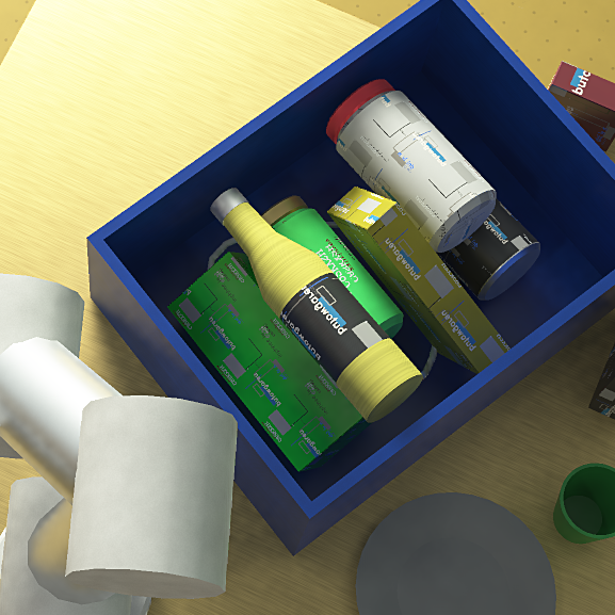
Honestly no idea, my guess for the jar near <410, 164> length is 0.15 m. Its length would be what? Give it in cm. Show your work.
Depth ≈ 174.7 cm
Edge pixels: (347, 98), (473, 232)
Size in the image = sqrt((473 - 347)^2 + (232 - 98)^2) = 184 px
Focal length ≈ 1980 px
Real size = depth * size in the image / focal length = 174.7 * 184 / 1980 = 16.2 cm
